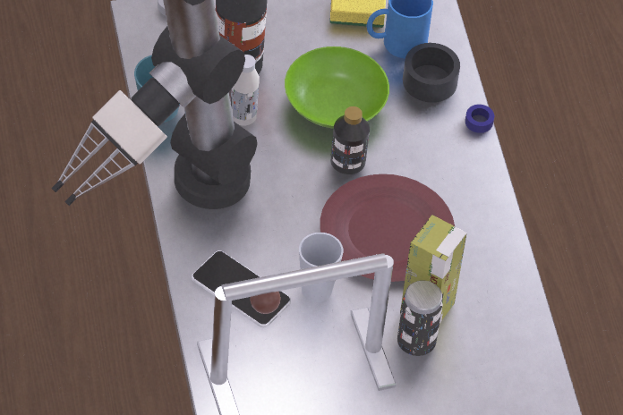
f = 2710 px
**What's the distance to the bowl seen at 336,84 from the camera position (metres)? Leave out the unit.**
4.78

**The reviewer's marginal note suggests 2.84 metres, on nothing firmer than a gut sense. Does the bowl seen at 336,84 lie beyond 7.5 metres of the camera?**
No

